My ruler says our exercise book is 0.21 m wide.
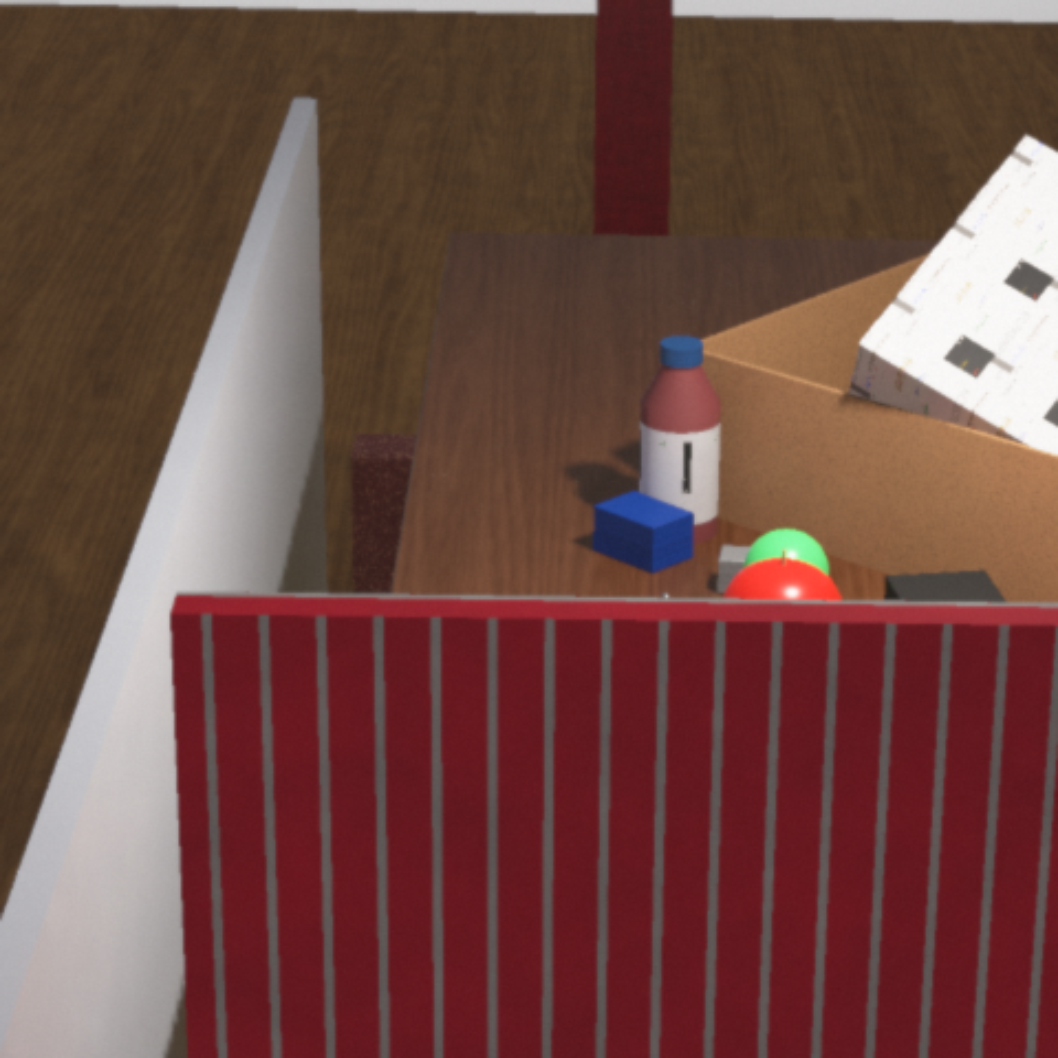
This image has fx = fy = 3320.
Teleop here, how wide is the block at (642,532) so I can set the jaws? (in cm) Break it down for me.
Distance ≈ 227.6 cm
Opposite edges: (630, 563), (654, 499)
Size in the image = √((654 − 630)² + (563 − 499)²) = 68 px
Real size = distance × size in the image / focal length = 227.6 × 68 / 3320 = 4.7 cm
